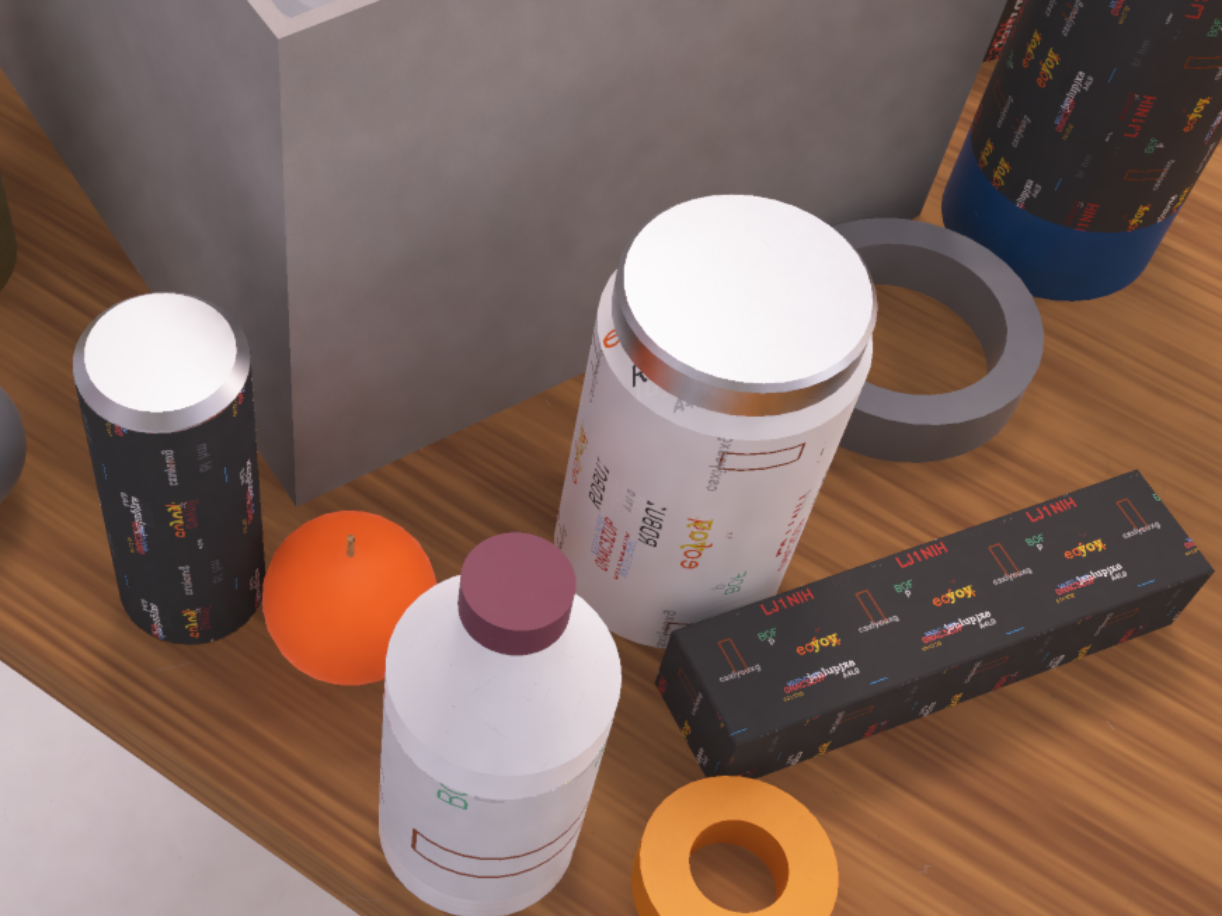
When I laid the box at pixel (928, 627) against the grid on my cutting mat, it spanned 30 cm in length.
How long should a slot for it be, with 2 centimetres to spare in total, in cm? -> It works out to 32 centimetres.
